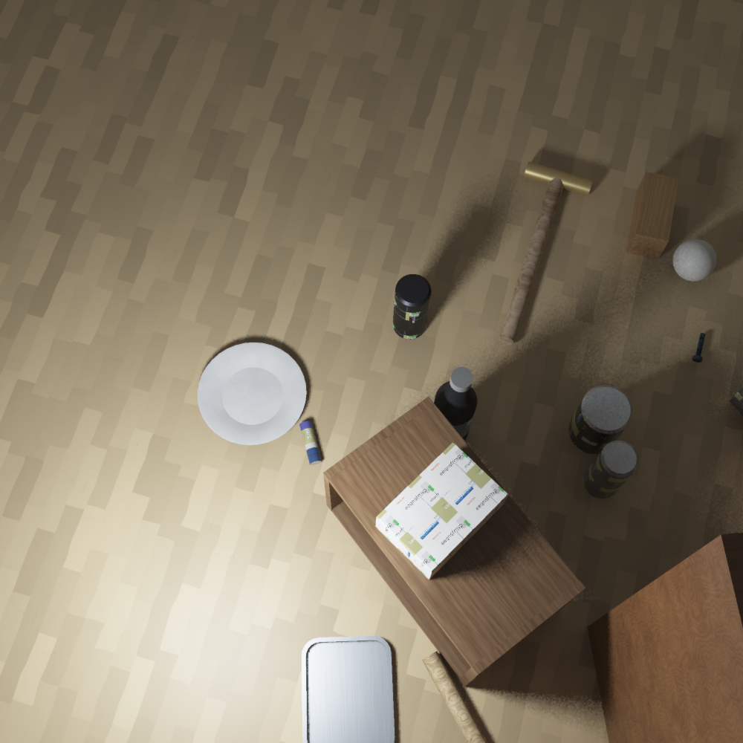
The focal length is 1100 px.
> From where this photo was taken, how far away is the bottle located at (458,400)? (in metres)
1.5
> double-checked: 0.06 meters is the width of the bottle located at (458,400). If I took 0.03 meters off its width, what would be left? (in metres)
0.03
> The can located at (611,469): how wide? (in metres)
0.05
